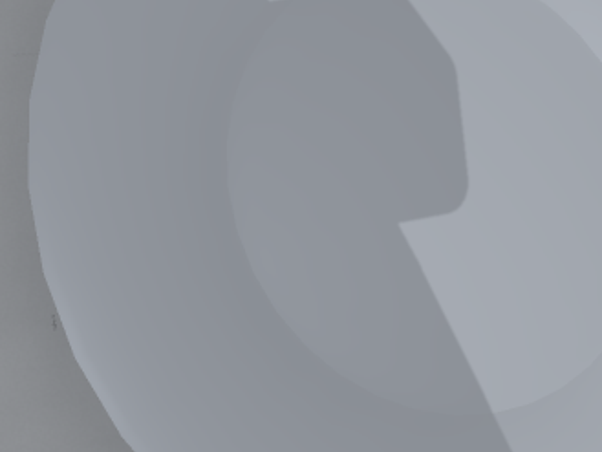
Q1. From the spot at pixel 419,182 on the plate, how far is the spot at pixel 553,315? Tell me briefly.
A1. I'd say 0.051 m.

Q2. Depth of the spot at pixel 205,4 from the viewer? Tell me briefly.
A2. It's about 0.207 m away.

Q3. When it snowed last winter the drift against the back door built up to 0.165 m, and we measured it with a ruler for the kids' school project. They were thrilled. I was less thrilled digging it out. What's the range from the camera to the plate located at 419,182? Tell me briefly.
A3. It's 0.223 m away.

